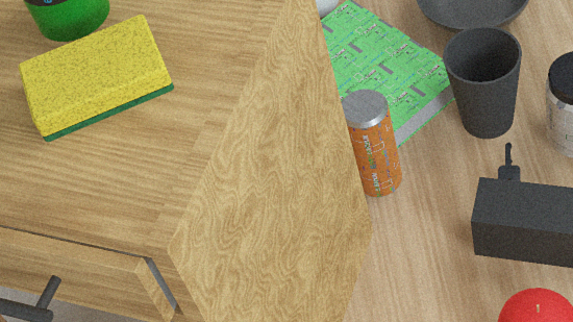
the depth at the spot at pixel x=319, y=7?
Roughly 1316mm.

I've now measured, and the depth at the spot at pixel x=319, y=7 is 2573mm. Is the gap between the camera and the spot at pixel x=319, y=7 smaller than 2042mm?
No.

